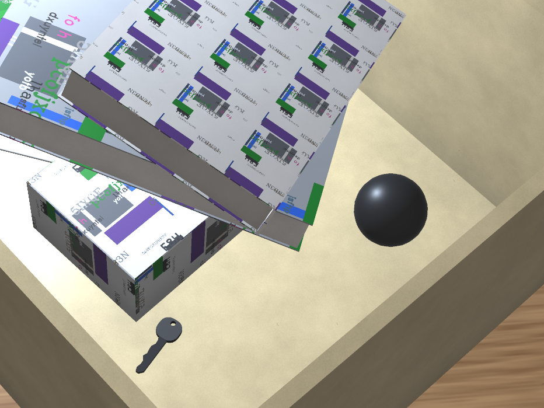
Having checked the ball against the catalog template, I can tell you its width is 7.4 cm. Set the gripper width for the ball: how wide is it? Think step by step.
Physical size: about 7.4 cm (from the question)
There's nothing to calculate: the width is 7.4 cm.
